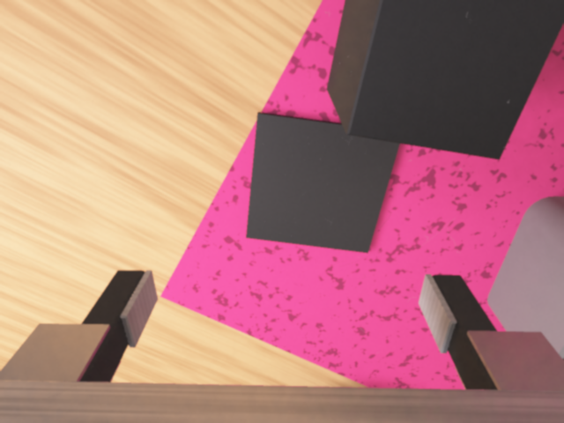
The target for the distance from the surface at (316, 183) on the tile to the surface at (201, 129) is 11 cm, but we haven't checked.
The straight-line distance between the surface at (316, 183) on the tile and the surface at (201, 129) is 8 cm.
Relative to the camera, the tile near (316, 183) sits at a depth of 24 cm.
